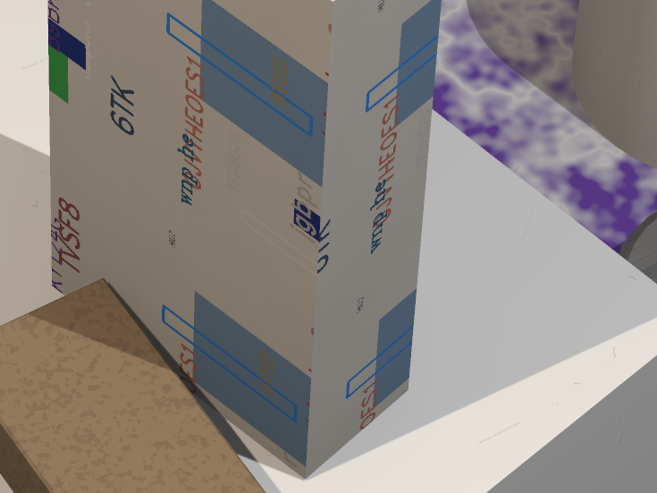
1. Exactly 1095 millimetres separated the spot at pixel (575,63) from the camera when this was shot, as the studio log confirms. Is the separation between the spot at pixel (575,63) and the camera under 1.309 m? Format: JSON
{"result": true}
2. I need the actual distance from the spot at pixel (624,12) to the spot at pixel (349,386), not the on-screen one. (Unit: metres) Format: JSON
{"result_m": 0.249}
